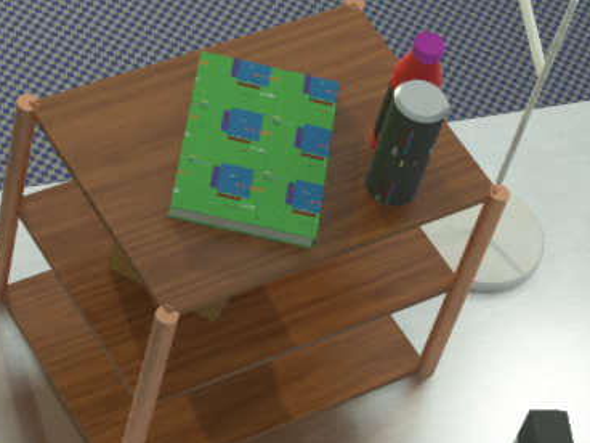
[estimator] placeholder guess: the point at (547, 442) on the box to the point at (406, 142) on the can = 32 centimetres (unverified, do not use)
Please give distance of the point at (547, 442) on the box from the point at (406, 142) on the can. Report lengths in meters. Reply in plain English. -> Estimated: 0.43 m.
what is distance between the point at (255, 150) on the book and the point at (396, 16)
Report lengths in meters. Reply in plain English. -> approx 1.56 m
